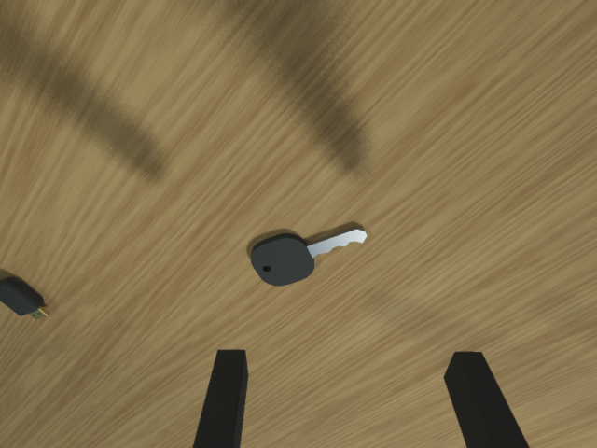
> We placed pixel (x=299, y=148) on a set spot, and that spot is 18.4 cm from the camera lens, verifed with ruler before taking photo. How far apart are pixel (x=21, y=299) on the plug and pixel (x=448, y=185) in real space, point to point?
It comes to 25.7 cm.
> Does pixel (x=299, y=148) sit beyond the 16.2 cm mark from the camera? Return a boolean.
True
